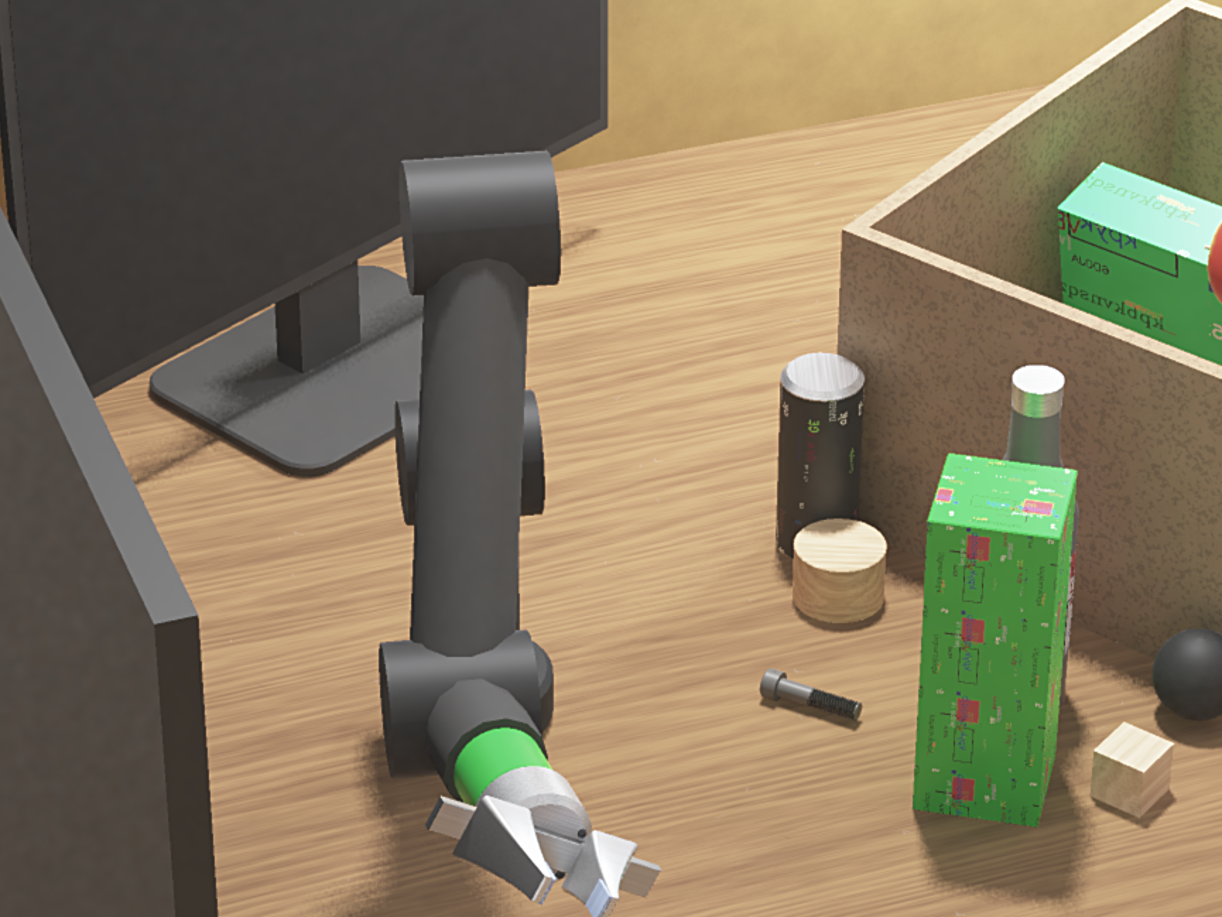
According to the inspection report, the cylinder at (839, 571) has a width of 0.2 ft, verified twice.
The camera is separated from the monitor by 9.8 ft.
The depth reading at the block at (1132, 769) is 8.9 ft.
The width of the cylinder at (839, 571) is 0.2 ft.
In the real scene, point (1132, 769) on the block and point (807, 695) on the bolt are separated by 0.8 ft, point to point.
